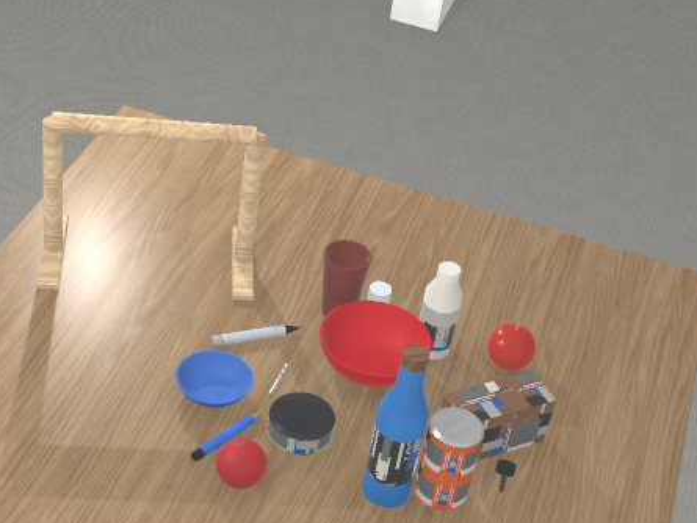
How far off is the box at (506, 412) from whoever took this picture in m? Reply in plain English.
Looks like 1.73 metres.
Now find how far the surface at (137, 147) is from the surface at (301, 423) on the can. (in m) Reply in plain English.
Looks like 0.68 metres.
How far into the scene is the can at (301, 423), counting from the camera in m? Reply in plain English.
It's about 1.73 metres away.
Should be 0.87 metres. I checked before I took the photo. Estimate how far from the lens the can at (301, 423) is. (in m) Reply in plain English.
Depth: 0.87 metres.
